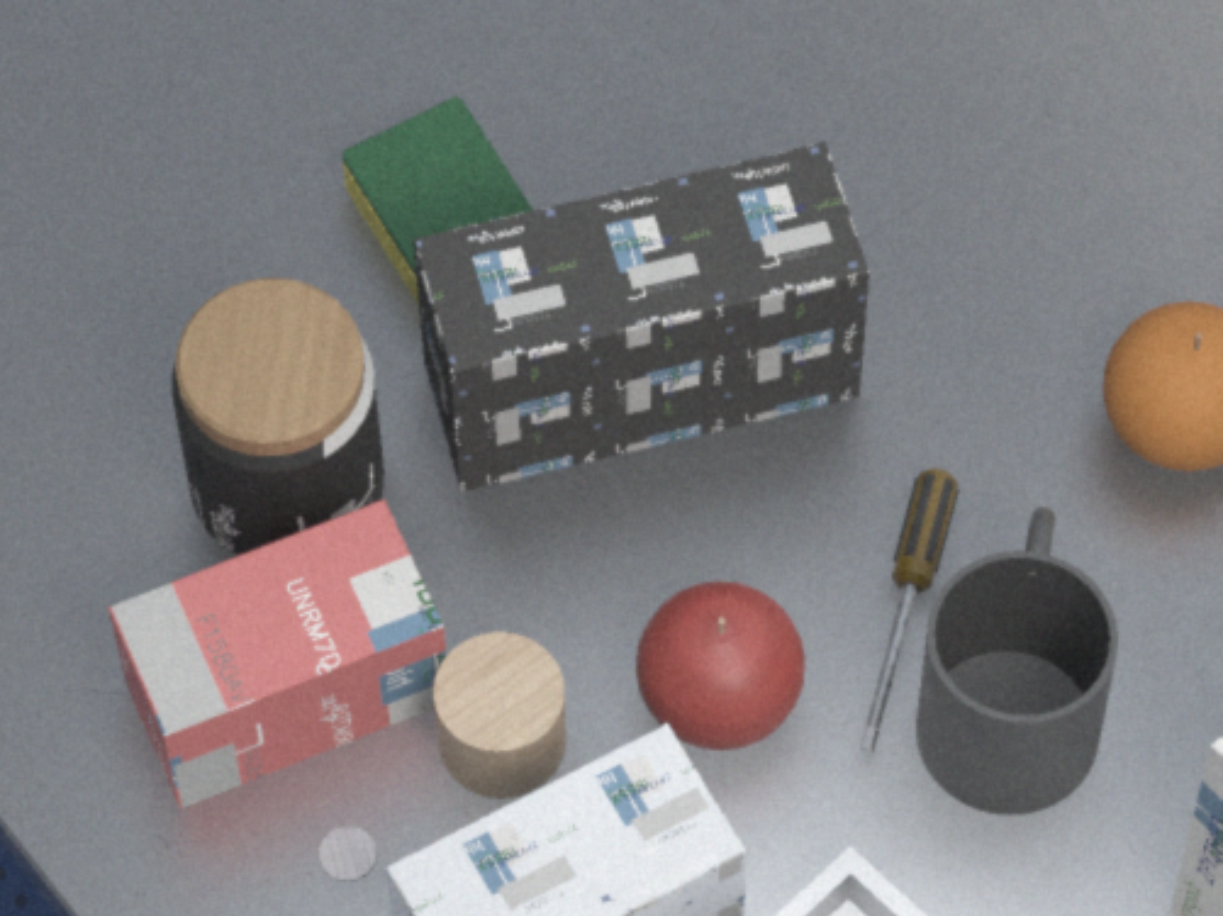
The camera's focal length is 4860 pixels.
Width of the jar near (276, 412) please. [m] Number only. 0.08
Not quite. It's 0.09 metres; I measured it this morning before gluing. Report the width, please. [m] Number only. 0.09
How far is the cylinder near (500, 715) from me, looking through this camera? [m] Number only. 2.18
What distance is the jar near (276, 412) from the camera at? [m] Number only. 2.17
